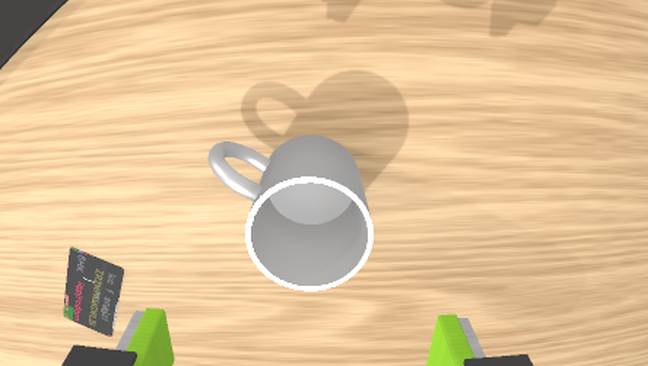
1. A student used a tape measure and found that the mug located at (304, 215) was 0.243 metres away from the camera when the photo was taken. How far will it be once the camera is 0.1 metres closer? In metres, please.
0.143
